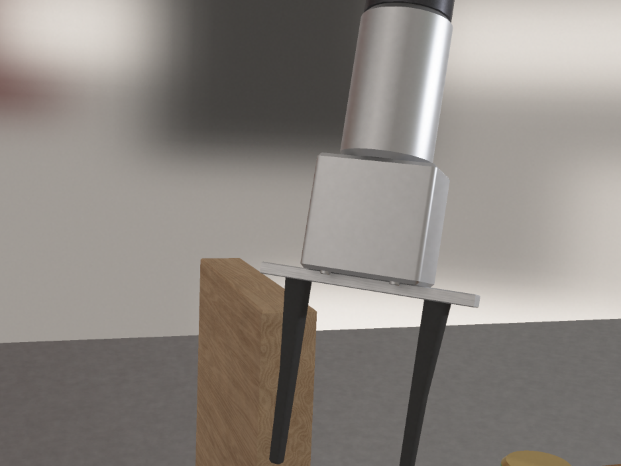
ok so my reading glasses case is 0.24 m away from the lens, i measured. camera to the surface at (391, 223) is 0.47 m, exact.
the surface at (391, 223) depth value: 0.47 m.
